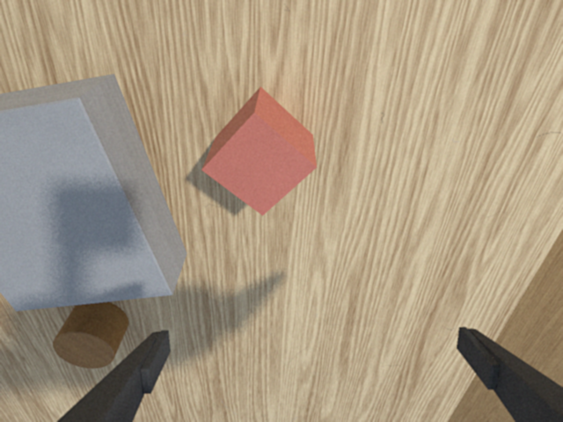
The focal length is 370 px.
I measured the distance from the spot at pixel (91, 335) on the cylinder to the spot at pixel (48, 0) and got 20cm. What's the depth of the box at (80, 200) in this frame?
18.1cm
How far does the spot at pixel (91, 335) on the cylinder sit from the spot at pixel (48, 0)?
20cm
